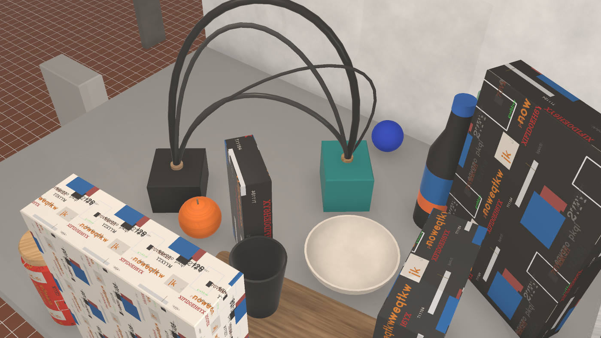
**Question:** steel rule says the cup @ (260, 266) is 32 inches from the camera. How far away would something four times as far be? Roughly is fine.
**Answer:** 128 inches

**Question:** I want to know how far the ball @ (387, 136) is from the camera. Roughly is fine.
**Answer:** About 41 inches

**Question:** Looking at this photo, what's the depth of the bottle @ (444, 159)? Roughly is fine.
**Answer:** About 33 inches

